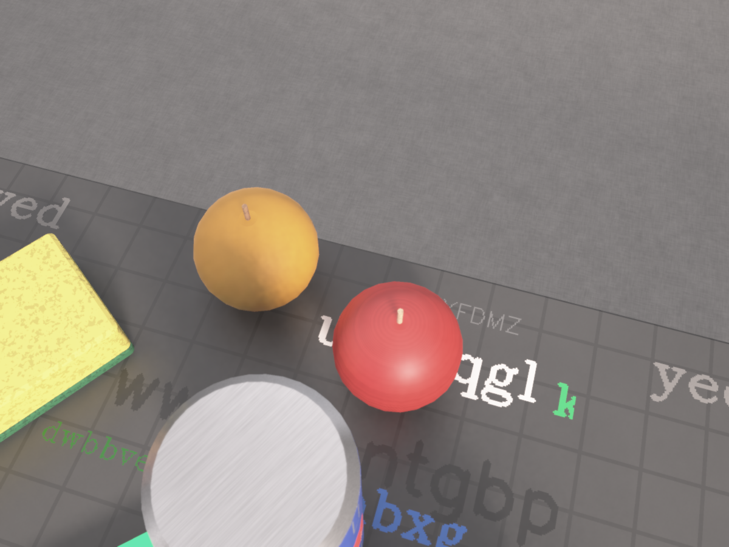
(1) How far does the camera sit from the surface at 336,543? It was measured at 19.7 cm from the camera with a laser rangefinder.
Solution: 19.7 cm
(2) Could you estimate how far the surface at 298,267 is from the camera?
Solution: approximately 32.9 cm
